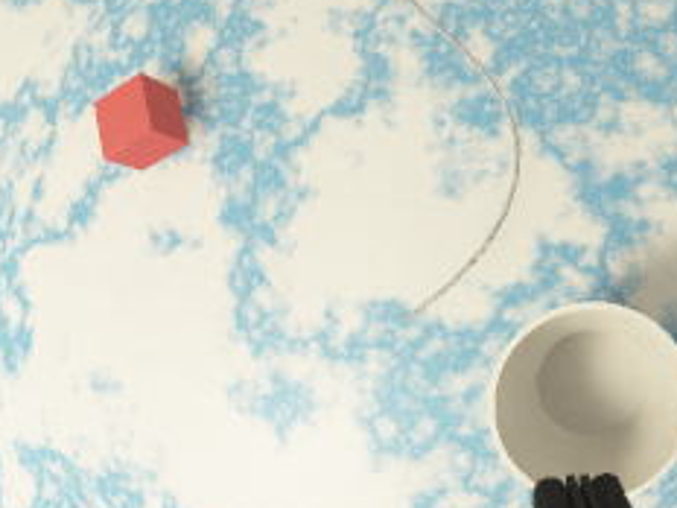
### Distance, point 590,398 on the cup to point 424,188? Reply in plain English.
The distance is about 15 cm.

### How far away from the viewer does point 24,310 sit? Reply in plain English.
Close to 47.8 cm.

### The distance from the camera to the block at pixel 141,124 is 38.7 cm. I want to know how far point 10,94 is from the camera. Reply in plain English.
That's 50.5 cm.

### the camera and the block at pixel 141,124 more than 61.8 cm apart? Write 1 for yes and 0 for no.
0

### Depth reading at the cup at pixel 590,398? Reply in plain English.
Depth: 31.5 cm.

